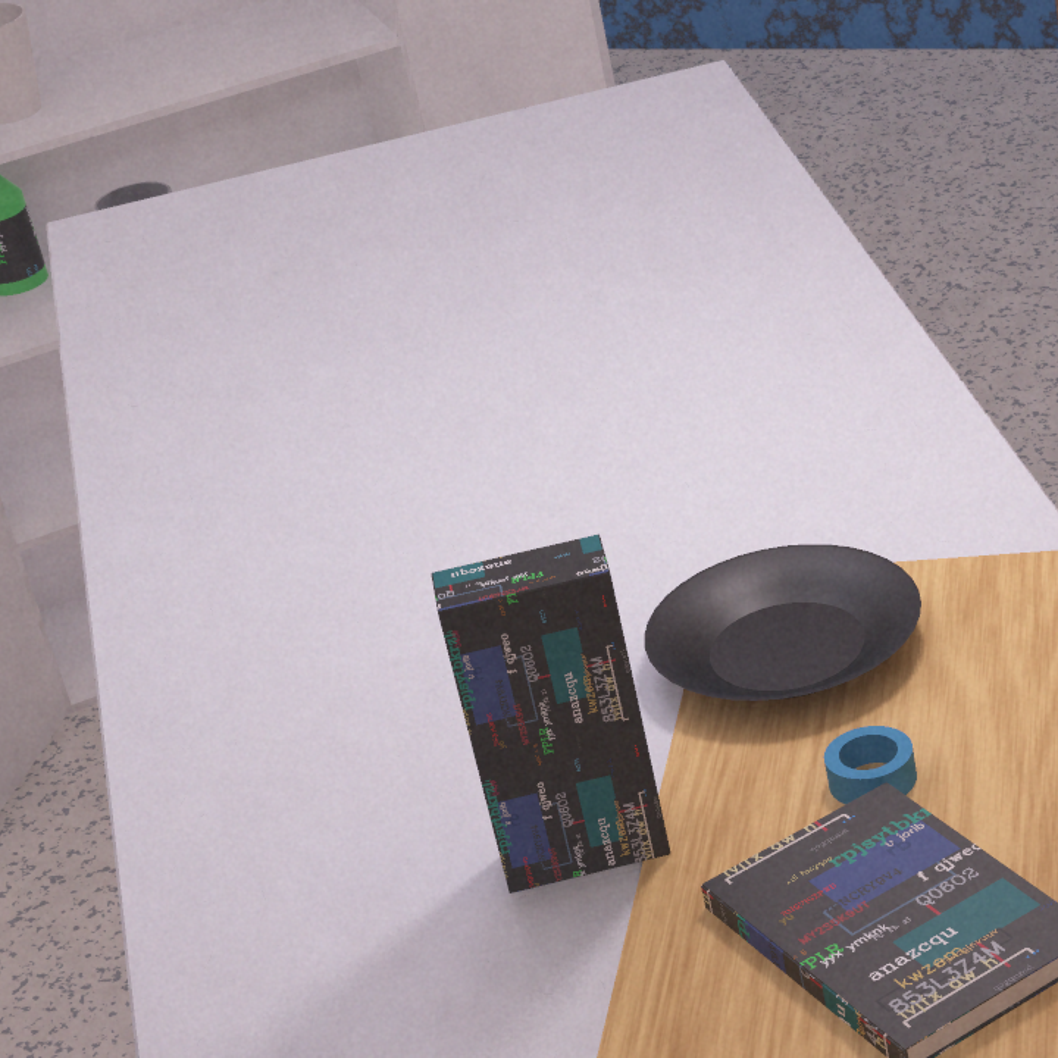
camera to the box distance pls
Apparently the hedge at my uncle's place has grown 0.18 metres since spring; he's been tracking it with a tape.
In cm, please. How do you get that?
Actual size ≈ 8.7 cm
Edges: (468, 733), (636, 693)
Size in pixels = sqrt((636 - 468)^2 + (733 - 693)^2) = 173 px
Focal length ≈ 2850 px
Depth = focal length * actual size / size in pixels = 2850 * 8.7 / 173 = 143.3 cm
